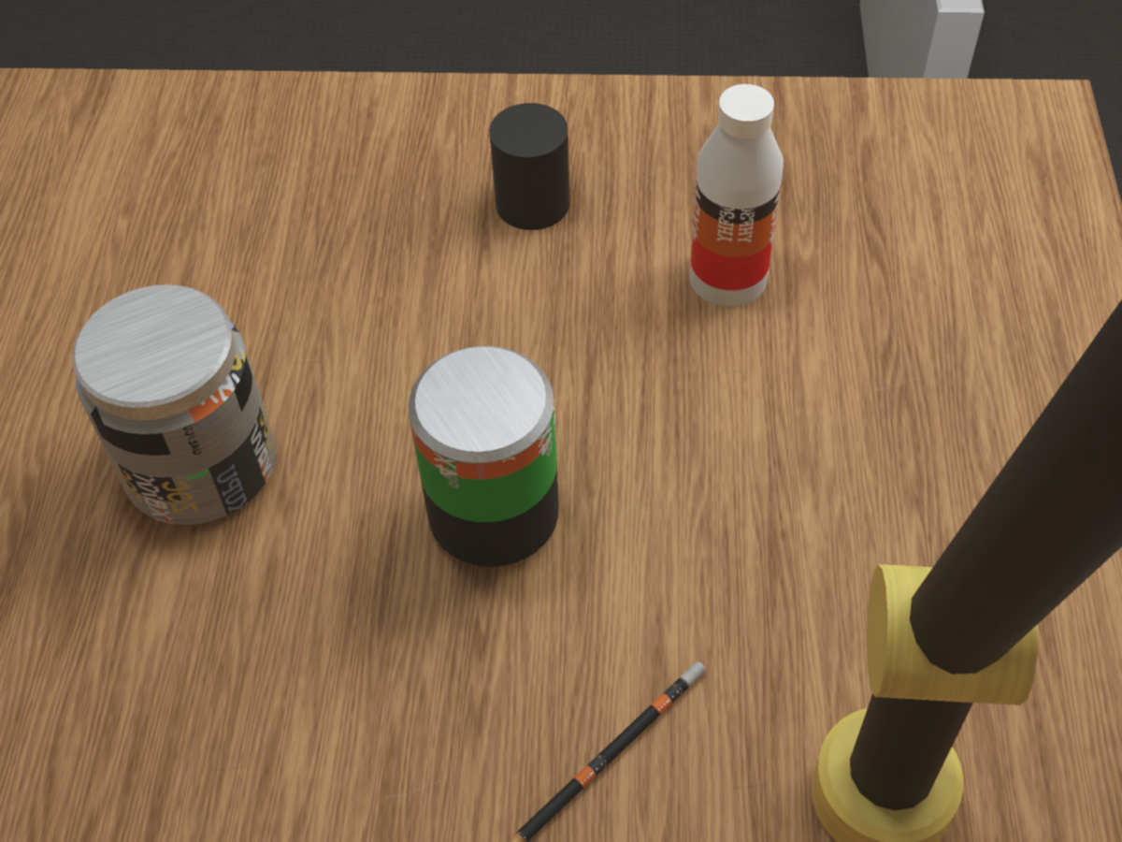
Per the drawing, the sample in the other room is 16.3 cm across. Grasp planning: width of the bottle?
4.8 cm.

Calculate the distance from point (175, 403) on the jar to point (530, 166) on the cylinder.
28.7 cm.

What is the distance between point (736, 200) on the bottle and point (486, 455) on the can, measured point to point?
23.2 cm.

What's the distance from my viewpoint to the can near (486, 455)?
70.2 cm.

